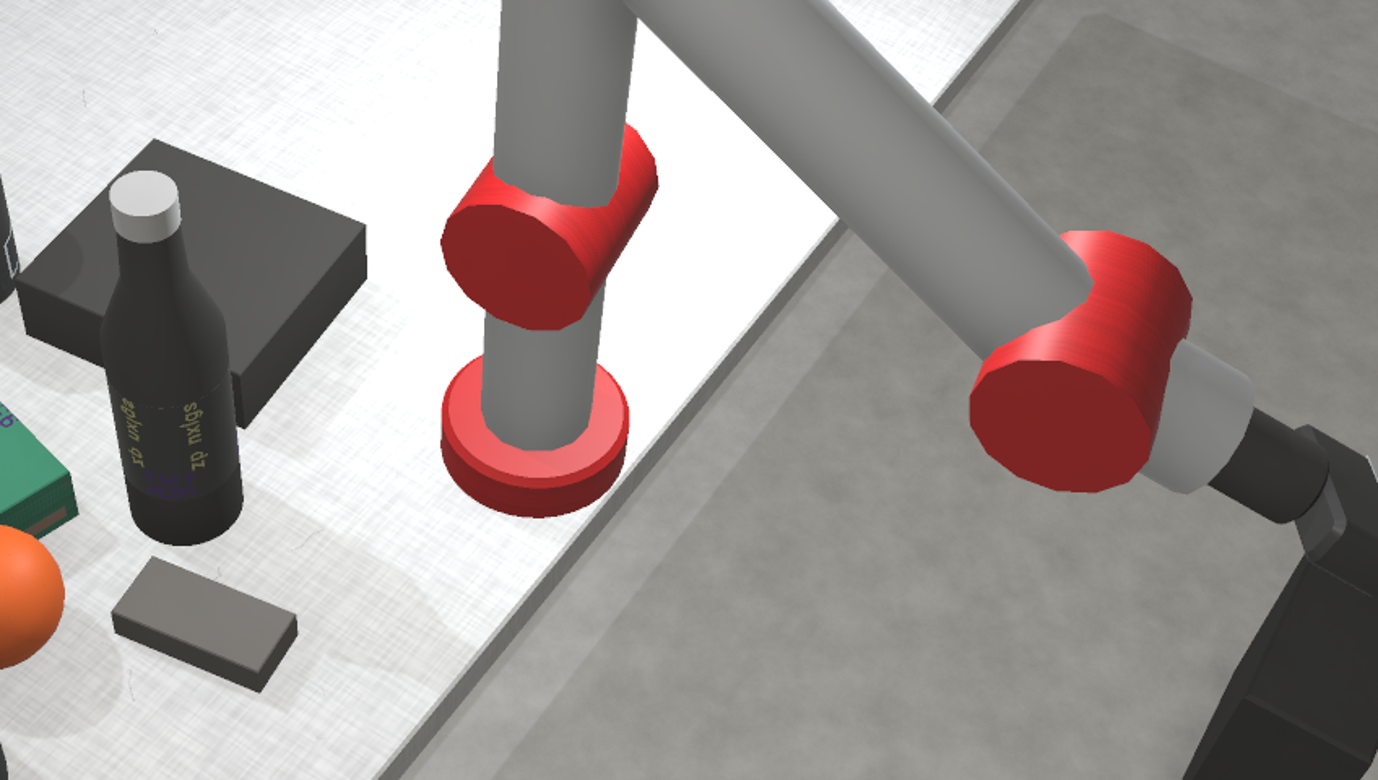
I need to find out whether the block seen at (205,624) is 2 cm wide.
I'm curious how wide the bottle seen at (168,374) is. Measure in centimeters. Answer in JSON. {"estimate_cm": 5.8}
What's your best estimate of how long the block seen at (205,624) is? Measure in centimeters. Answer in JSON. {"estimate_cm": 8.7}
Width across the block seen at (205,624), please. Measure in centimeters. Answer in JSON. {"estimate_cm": 4.3}
